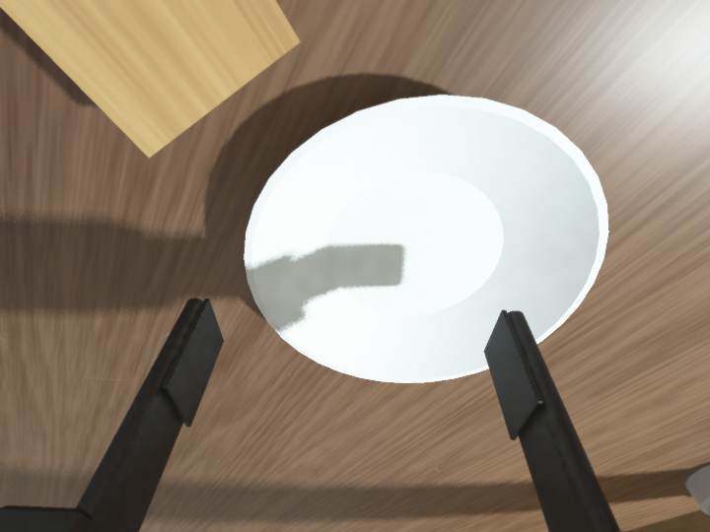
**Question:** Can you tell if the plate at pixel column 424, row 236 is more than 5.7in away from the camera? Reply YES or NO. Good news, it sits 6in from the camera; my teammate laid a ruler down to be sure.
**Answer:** YES

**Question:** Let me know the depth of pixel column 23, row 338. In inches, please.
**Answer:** approximately 8.1in

